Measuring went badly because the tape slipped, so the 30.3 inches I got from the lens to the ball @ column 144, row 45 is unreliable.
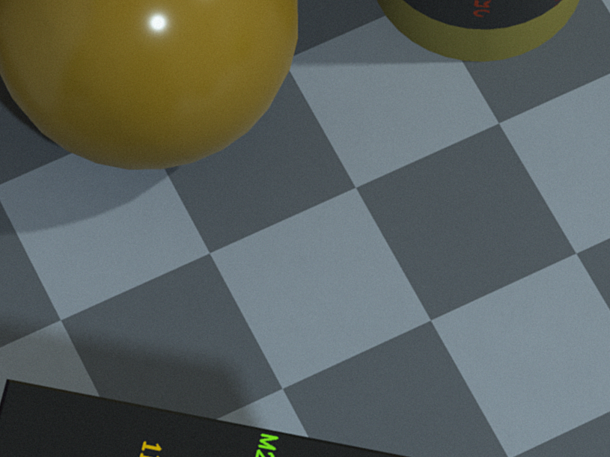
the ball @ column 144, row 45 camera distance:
24.7 inches
